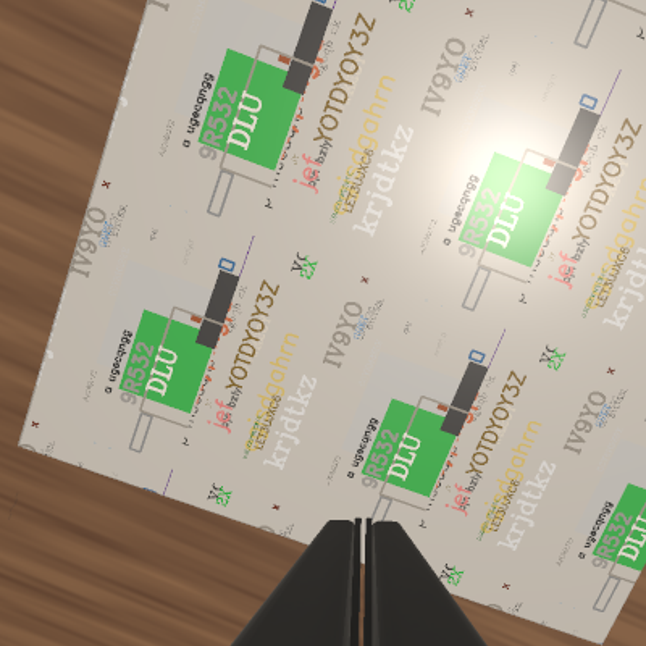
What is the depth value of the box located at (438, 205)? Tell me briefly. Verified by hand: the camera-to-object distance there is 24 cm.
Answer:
You said it's 24 cm.
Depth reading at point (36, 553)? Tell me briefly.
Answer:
The camera is 31.9 cm from point (36, 553).
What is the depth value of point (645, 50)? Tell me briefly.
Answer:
22.2 cm from the camera.
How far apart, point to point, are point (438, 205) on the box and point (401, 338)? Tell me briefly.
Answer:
It comes to 4.8 cm.
